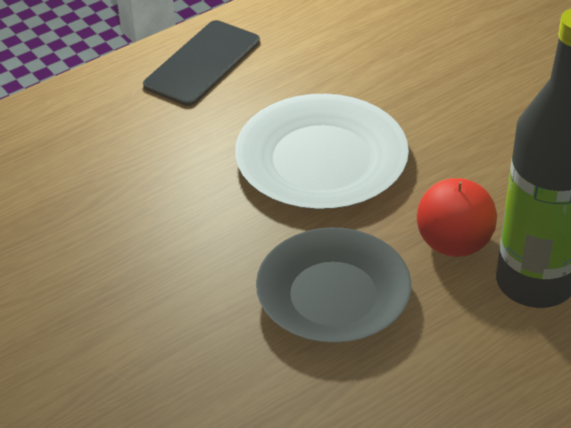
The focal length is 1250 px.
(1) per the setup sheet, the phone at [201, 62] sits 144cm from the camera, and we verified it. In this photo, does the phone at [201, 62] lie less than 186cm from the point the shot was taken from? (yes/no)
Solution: yes
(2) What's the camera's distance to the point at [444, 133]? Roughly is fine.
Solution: approx. 135cm
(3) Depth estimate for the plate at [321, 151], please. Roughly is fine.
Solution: approx. 133cm
